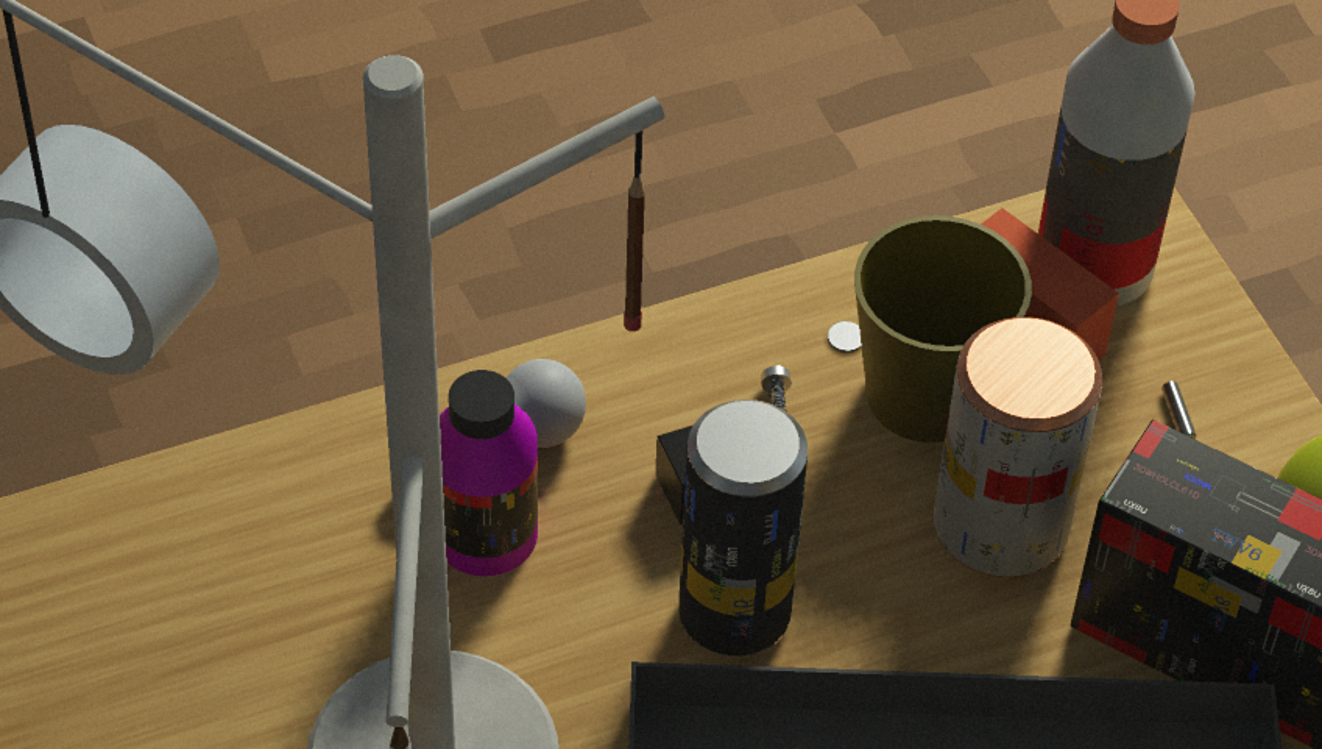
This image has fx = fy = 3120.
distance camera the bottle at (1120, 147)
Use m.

Around 1.5m.

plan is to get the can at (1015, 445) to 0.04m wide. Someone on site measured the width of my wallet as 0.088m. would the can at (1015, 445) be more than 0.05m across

Yep

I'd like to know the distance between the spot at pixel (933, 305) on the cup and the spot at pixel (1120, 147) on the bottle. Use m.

Looks like 0.12m.

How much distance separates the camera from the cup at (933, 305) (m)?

It's 1.55m away.

